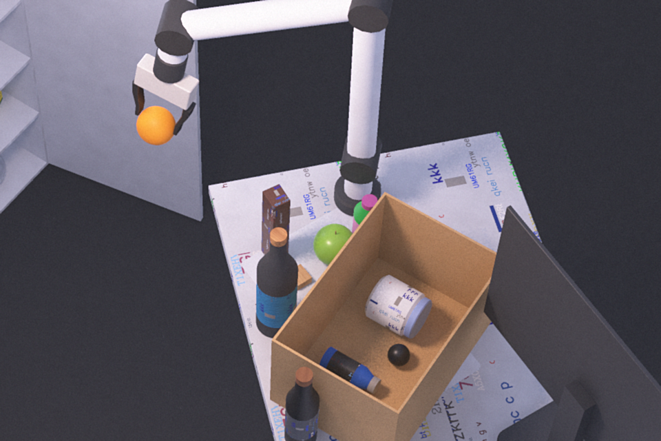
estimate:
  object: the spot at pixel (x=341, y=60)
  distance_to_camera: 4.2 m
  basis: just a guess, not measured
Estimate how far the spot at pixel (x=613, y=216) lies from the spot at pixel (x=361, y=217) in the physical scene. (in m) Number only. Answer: 1.43
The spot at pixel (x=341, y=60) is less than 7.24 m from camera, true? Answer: Yes
